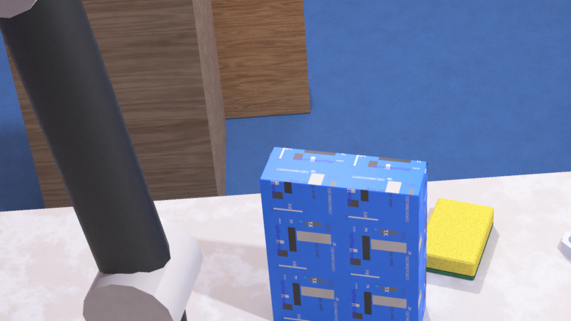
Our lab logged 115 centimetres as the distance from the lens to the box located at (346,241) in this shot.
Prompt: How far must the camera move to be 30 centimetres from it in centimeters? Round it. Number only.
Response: 85

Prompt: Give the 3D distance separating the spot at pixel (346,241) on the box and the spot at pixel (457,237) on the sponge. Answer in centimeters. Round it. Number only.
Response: 21

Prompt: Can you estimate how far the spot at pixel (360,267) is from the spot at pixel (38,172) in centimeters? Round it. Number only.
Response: 118

